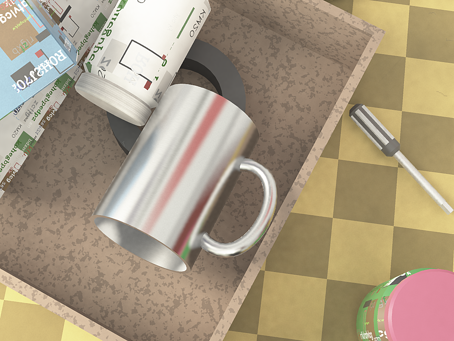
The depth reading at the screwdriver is 58.6 cm.
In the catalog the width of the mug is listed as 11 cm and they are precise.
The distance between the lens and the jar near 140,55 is 52.3 cm.
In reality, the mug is 11 cm wide.
